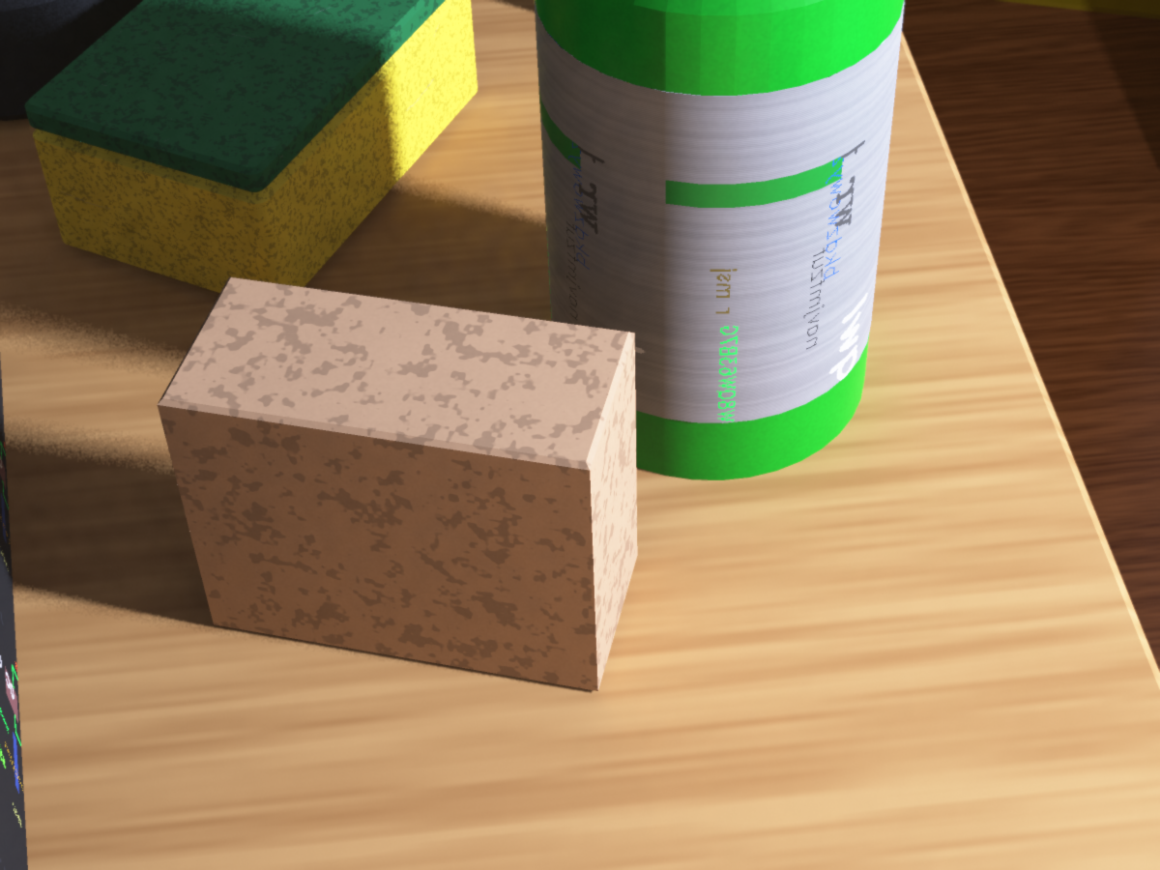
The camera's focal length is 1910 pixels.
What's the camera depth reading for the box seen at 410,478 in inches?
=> 11.5
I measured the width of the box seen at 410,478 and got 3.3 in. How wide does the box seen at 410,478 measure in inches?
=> 3.3
